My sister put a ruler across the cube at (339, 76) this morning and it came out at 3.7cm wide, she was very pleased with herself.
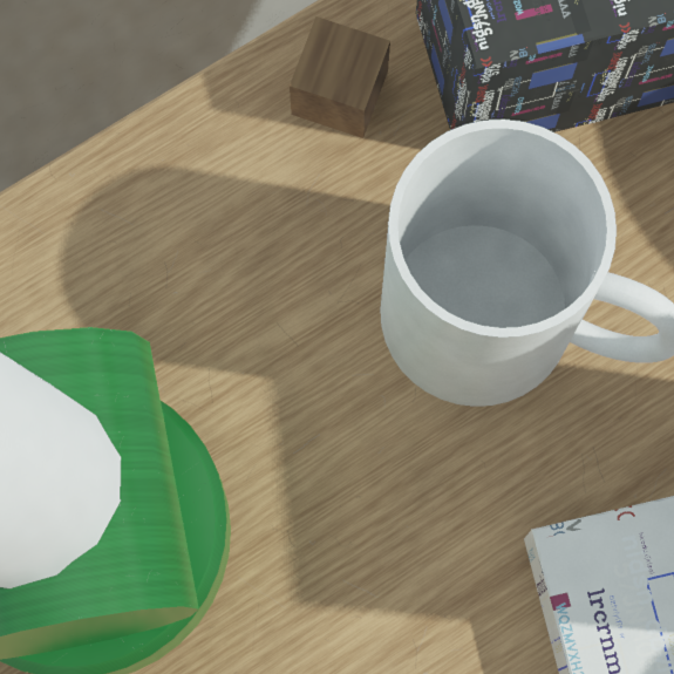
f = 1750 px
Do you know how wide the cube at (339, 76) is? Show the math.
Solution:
True size ≈ 3.7 cm (given)
There's nothing to calculate: the width is 3.7 cm.
